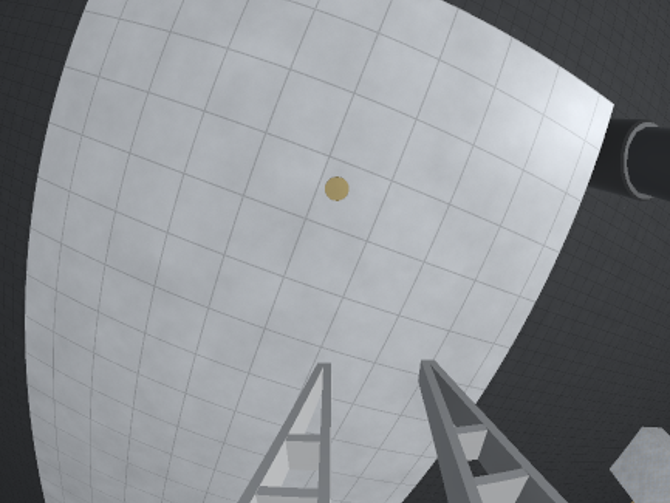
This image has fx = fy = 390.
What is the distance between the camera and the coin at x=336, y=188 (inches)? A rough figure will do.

approximately 13 in

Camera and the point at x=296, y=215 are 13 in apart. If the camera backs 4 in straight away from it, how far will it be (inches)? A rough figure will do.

17 in

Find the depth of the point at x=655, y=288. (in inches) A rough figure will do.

approximately 51 in

